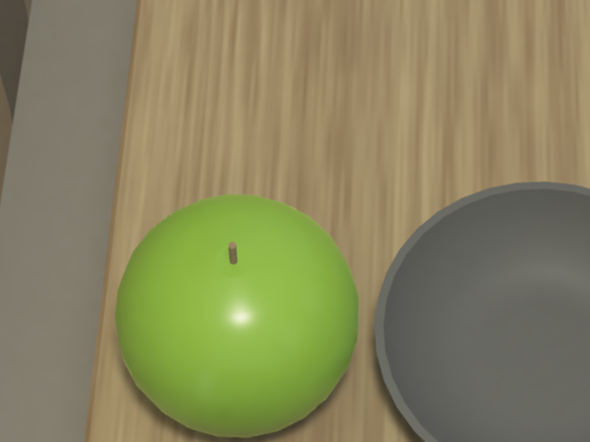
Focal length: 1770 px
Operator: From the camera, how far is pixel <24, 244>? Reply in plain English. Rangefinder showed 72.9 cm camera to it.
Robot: The distance between the lens and pixel <24, 244> is 72.9 cm.
